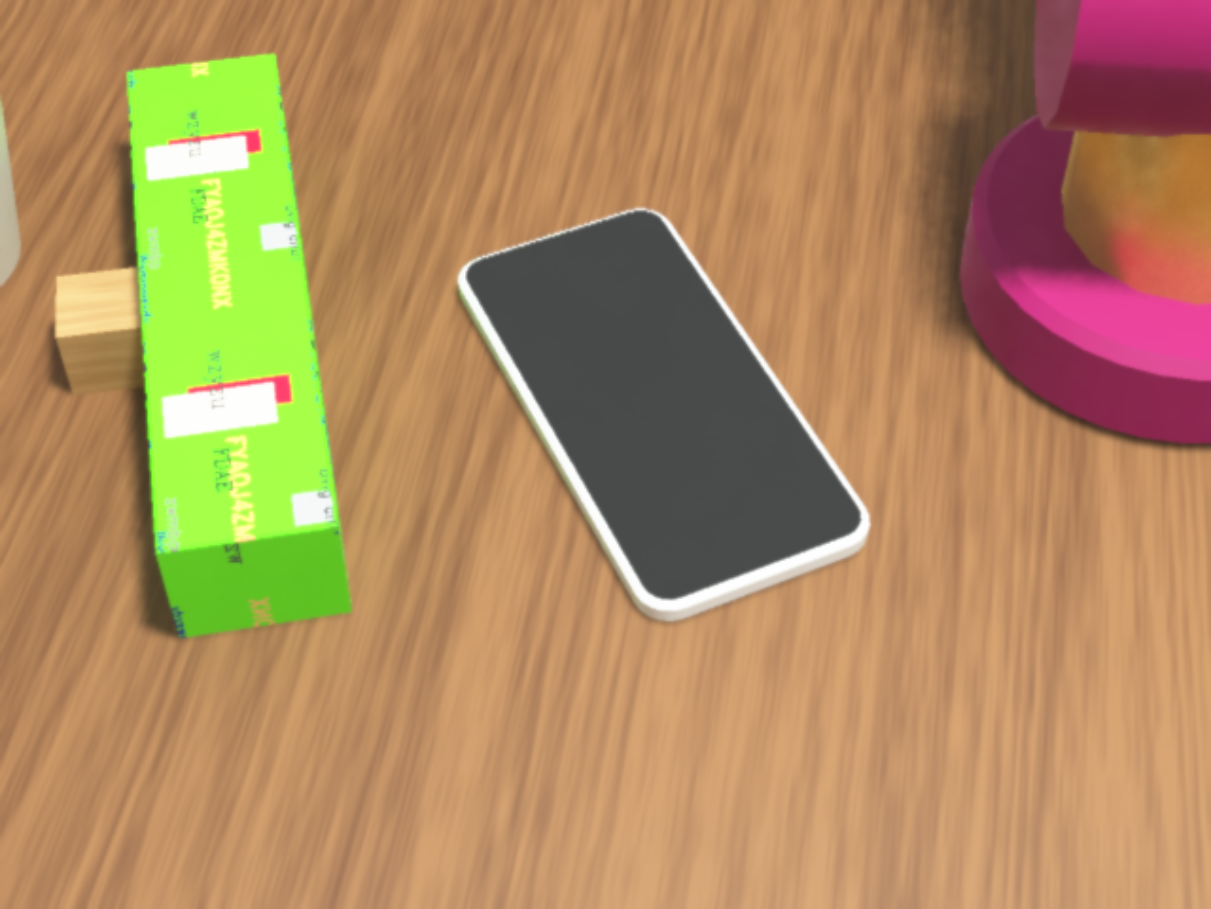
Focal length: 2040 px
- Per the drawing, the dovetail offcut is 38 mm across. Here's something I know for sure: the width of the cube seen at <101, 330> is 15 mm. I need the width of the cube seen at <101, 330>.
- 15 mm
